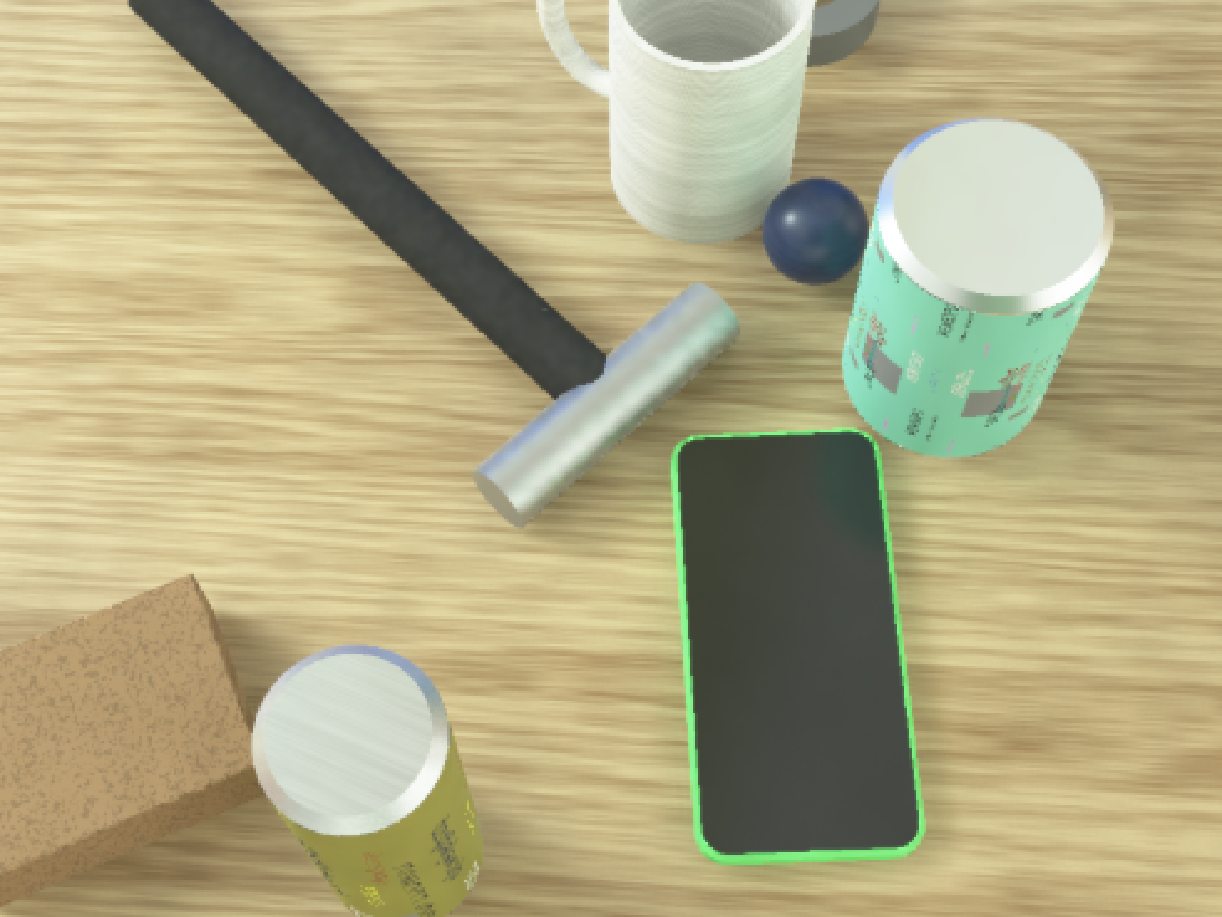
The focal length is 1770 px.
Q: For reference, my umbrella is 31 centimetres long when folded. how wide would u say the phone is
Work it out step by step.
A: Distance from the camera ≈ 60.6 cm
Opposite edges: (685, 654), (903, 640)
Size in the image = sqrt((903 - 685)^2 + (654 - 640)^2) = 218 px
True size = distance from the camera * size in the image / focal length = 60.6 * 218 / 1770 = 7.5 cm
